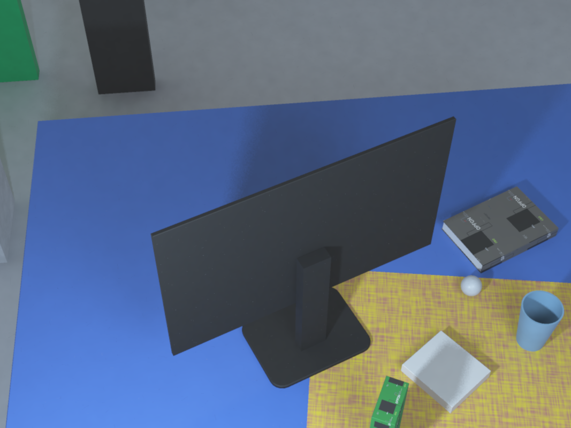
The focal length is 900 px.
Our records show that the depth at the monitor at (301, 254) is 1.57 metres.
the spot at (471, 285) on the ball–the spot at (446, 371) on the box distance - 0.2 metres
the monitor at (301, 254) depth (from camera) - 1.57 metres
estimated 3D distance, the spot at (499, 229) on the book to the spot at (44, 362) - 0.99 metres
